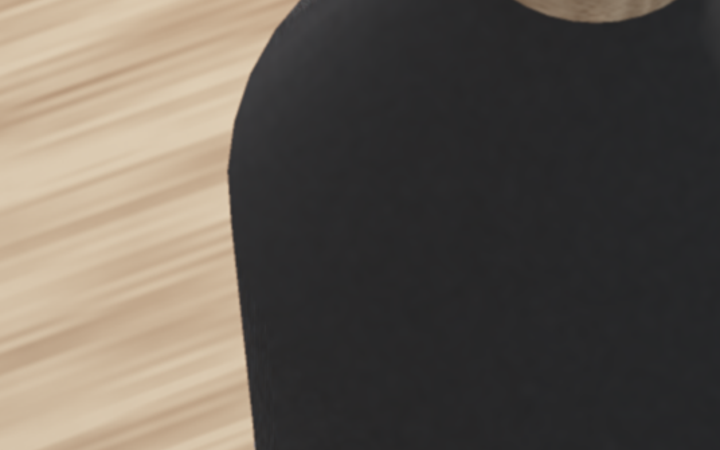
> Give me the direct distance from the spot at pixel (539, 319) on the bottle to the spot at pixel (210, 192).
~30.2 cm
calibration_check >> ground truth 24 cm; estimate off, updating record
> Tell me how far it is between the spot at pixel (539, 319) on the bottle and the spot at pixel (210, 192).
Straight line: 24 cm.
